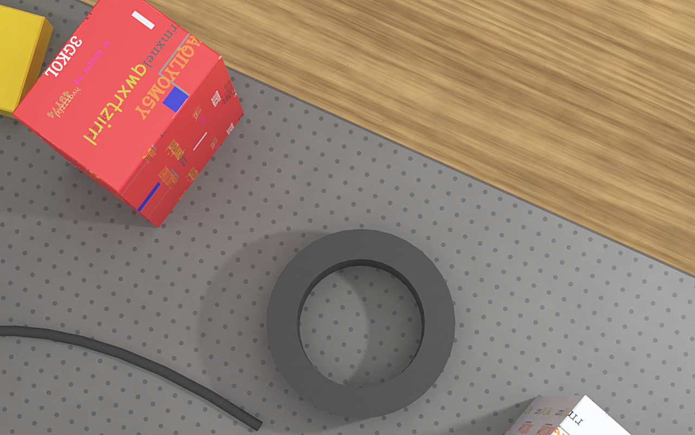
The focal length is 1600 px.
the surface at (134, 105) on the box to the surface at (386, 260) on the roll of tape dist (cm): 19
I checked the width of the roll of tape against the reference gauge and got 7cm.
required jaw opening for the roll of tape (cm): 7
